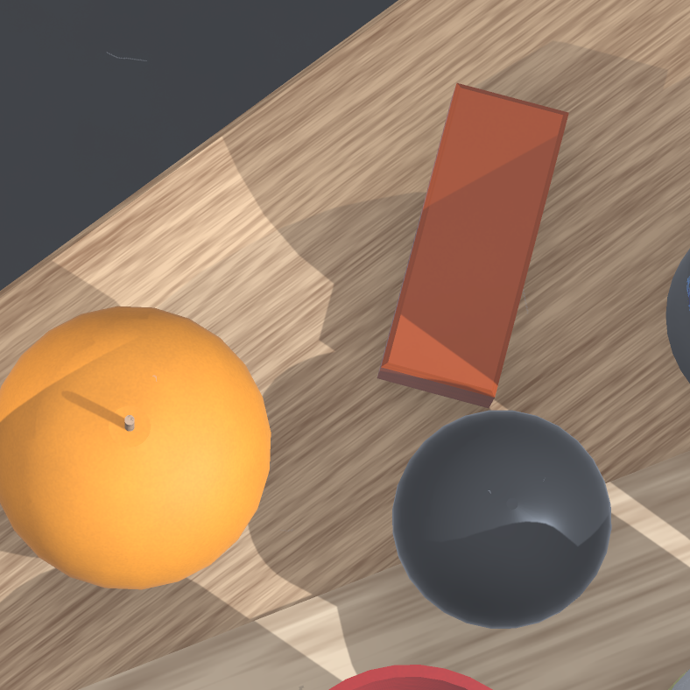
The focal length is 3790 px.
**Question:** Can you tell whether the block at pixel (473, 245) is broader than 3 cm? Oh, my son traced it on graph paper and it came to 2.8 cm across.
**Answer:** No.

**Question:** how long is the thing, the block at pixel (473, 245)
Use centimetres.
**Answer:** 7.3

